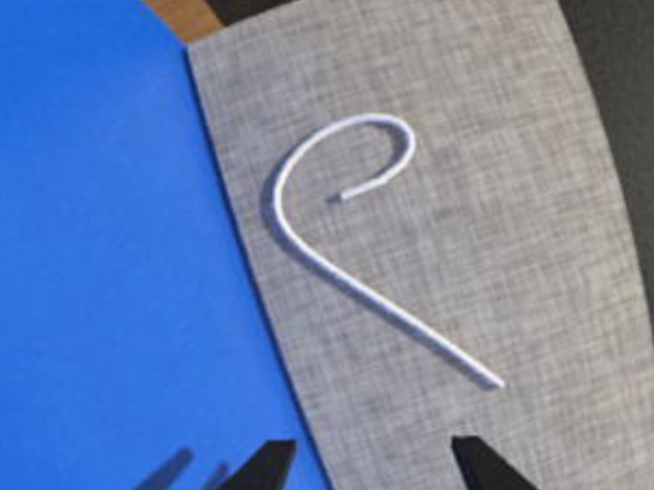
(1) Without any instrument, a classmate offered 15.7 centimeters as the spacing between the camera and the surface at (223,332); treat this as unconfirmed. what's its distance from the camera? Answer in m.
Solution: 0.25 metres or so.
